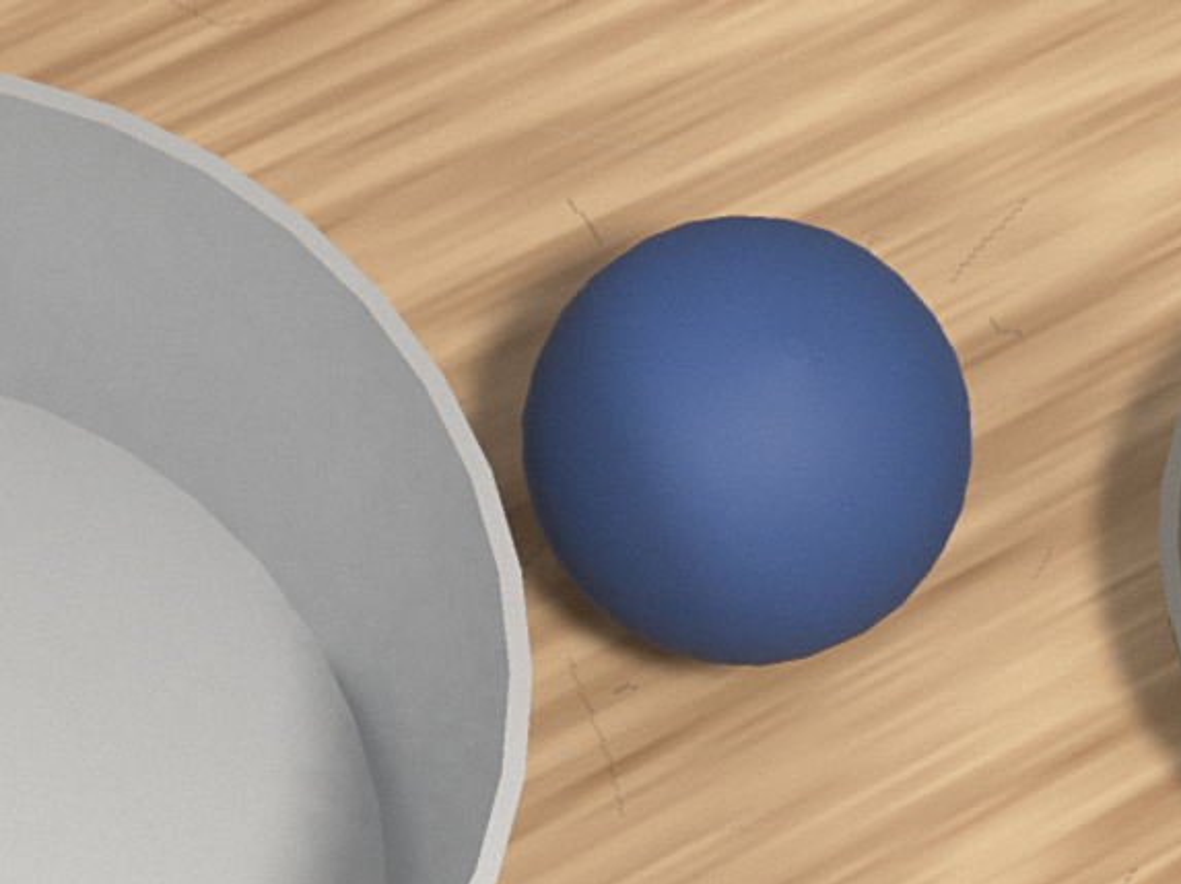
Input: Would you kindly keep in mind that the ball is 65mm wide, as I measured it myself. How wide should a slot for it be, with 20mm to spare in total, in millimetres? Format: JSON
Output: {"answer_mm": 85}
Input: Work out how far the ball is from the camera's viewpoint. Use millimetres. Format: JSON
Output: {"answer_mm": 843}
